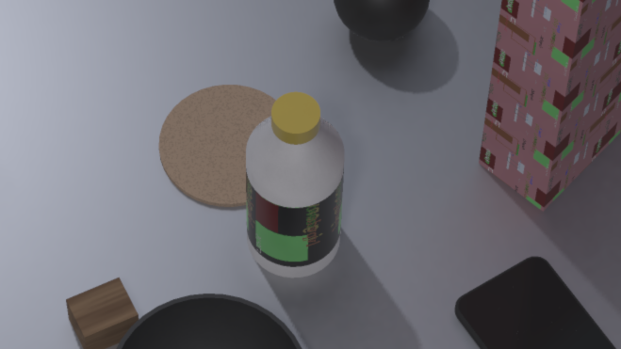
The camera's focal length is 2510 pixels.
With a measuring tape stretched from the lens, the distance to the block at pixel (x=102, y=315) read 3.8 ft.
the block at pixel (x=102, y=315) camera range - 3.8 ft
